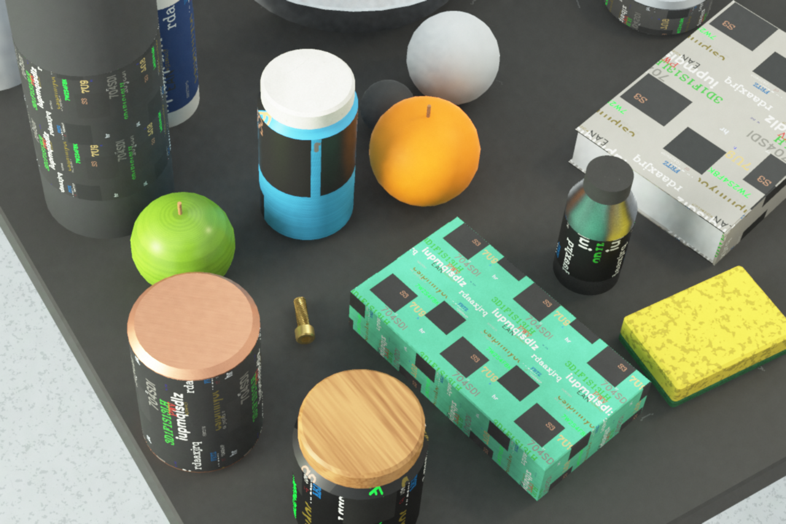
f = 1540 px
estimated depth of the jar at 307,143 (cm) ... 95.2
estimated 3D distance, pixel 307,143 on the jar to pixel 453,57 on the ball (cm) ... 16.5
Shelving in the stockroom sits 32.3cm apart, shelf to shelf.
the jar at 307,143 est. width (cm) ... 6.2
